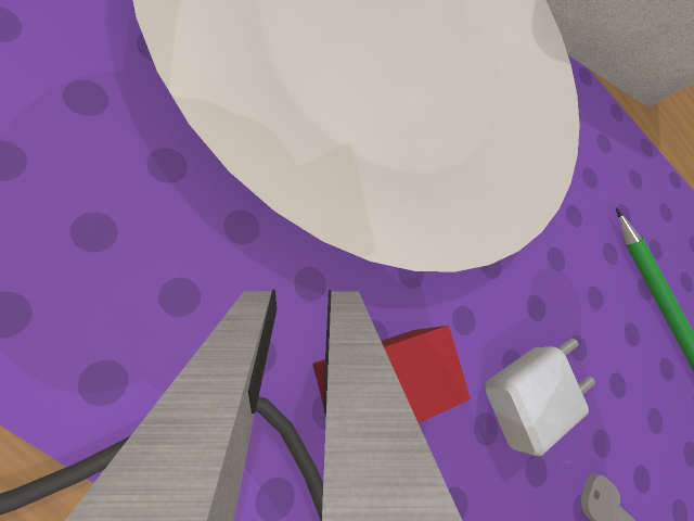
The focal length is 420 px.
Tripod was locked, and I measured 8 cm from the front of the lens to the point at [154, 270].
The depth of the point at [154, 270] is 8 cm.
